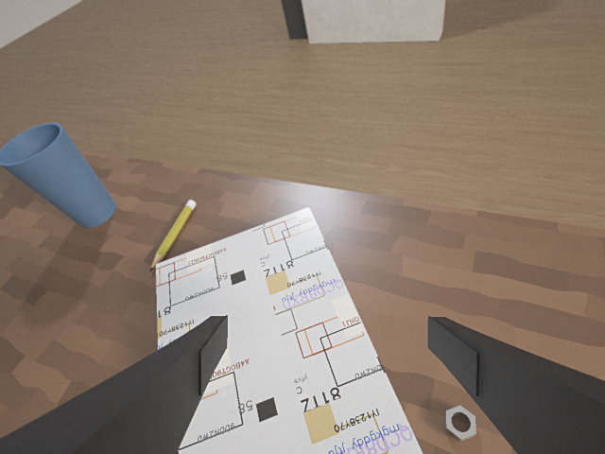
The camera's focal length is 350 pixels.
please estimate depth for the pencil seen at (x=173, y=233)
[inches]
14.2 inches
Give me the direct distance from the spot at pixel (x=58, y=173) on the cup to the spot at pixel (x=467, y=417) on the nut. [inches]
15.7 inches
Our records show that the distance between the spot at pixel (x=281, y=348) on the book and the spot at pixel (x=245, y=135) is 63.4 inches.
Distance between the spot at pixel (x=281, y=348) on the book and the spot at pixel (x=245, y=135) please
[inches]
63.4 inches
